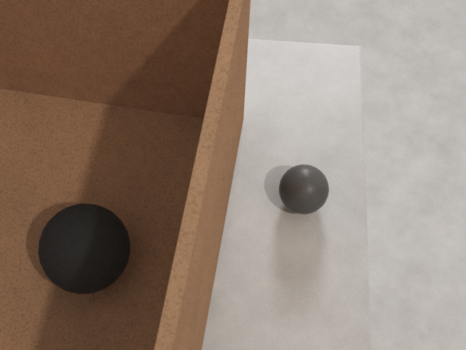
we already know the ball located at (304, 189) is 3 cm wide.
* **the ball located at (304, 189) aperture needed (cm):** 3
